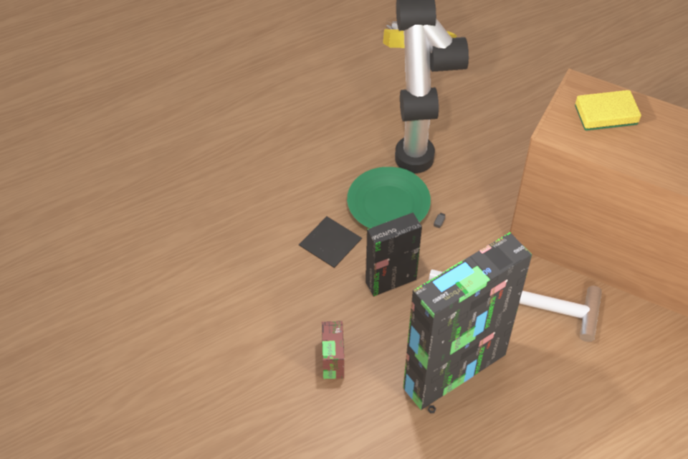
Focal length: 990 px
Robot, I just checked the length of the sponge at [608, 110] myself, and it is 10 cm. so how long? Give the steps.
Real size: about 10.0 cm (from the question)
No estimate is needed, so the answer is 10.0 cm.
